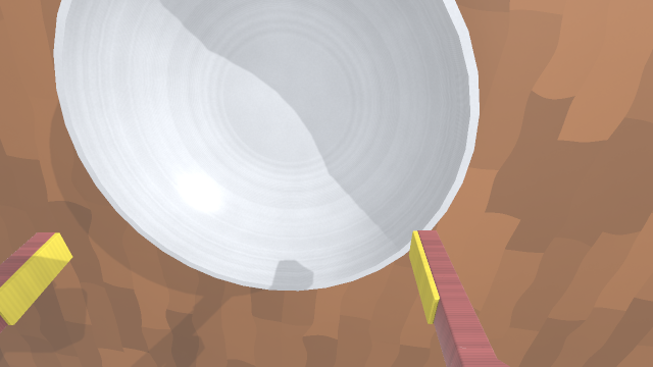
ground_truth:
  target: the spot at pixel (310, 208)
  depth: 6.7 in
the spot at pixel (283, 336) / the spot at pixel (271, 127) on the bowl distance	5.9 in
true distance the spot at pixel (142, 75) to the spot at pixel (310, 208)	3.6 in
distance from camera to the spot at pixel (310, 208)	6.7 in
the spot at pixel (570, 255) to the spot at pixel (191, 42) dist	8.4 in
